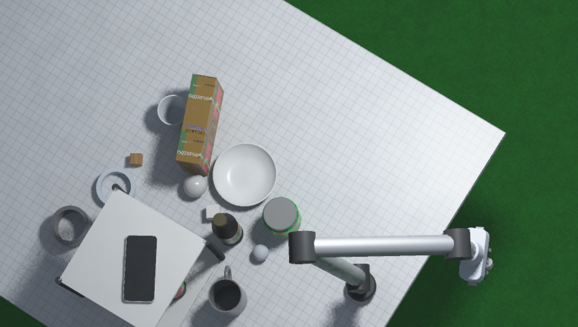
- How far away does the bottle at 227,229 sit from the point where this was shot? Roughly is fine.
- ~4.1 metres.
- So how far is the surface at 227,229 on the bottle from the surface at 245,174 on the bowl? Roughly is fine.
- ~0.2 metres.
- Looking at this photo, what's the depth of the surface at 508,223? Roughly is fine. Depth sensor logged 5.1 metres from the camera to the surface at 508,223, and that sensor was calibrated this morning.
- 5.1 metres.
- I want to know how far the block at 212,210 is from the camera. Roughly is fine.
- ~4.3 metres.
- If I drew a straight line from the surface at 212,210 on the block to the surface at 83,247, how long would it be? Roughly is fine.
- ~0.4 metres.
